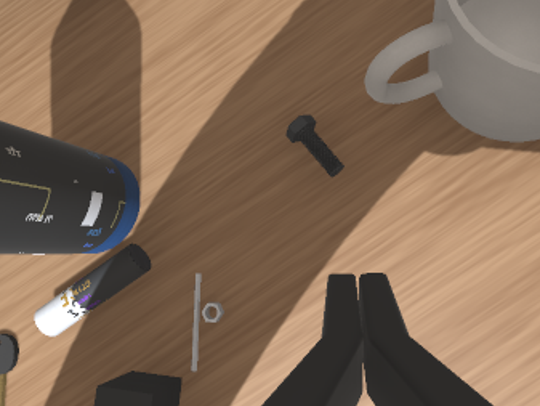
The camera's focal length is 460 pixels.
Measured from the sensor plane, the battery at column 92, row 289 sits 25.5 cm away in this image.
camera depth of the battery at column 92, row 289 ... 25.5 cm
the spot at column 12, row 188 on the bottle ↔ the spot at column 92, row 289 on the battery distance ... 8.3 cm
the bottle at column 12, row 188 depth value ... 18.9 cm
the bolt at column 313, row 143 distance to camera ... 23.5 cm
